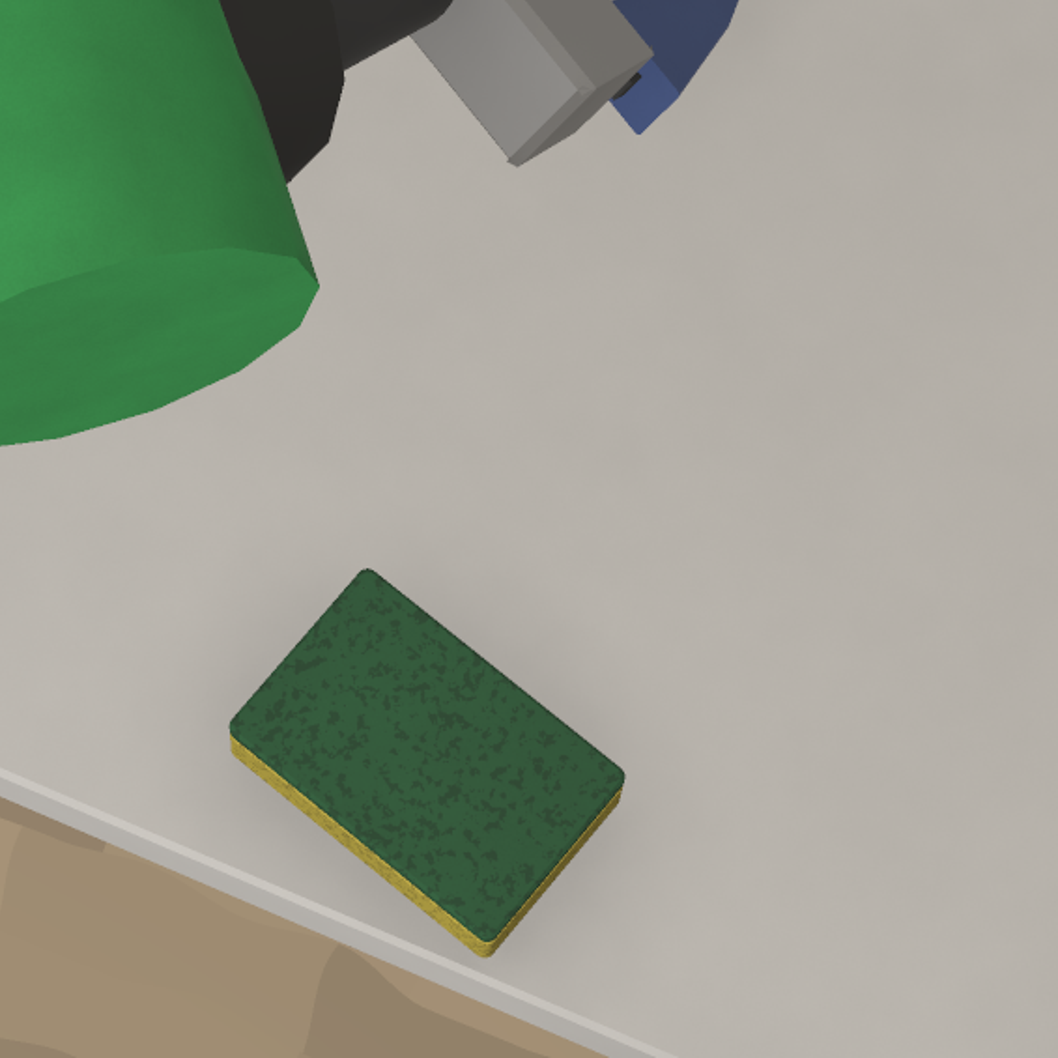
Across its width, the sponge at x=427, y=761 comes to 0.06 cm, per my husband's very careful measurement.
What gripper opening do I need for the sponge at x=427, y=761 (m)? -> That 0.06 cm doesn't fit this picture. I'd estimate 0.06 m.
